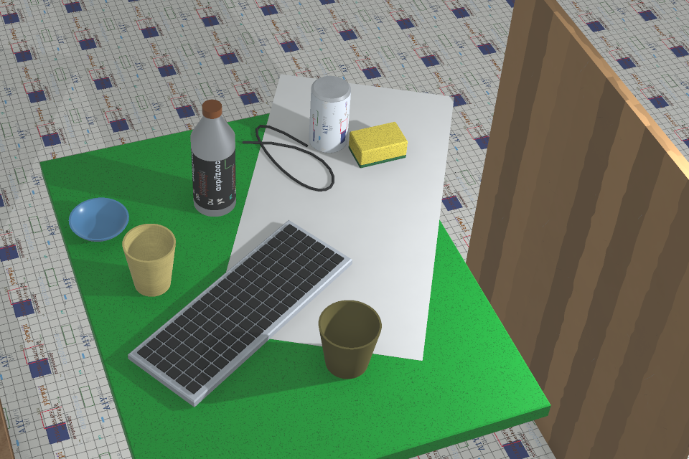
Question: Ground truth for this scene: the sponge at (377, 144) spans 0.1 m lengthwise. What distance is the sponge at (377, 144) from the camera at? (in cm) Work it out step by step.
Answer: Physical size ≈ 10.0 cm, as given
Edges: (350, 151), (405, 138)
Size in pixels = √((405 − 350)² + (151 − 138)²) = 57 px
Focal length ≈ 1240 px
Depth = focal length × physical size ÷ size in pixels = 1240 × 10.0 ÷ 57 = 217.5 cm
